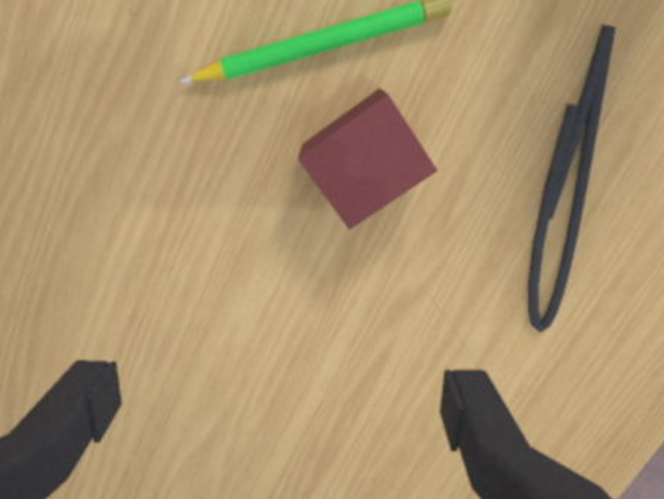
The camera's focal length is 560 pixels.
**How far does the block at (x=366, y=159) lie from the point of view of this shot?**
21.1 centimeters.

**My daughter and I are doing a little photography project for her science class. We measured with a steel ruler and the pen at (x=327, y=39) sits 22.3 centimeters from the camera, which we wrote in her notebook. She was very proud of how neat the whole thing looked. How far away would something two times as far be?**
44.6 centimeters.

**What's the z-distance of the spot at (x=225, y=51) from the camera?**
23.3 centimeters.

